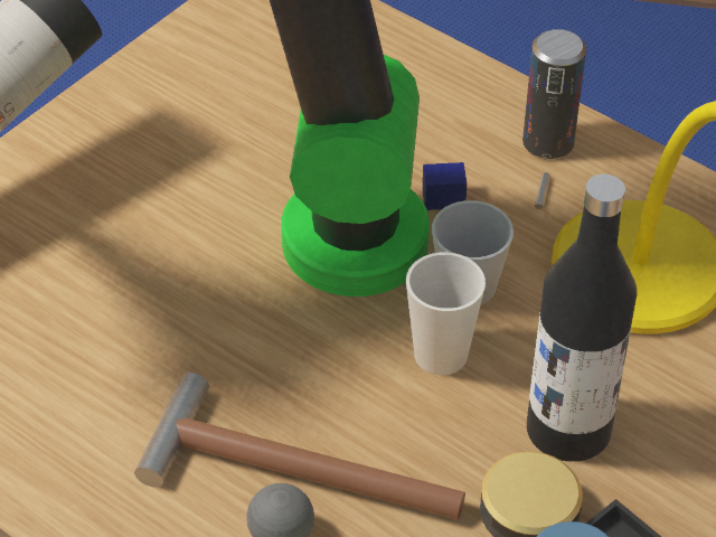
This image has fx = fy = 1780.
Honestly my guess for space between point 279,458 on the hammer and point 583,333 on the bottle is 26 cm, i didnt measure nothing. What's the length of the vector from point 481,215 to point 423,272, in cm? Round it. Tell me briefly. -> From point 481,215 to point 423,272 it is 11 cm.
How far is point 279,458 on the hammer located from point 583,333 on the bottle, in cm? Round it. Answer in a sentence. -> The Euclidean distance from point 279,458 on the hammer to point 583,333 on the bottle measures 29 cm.
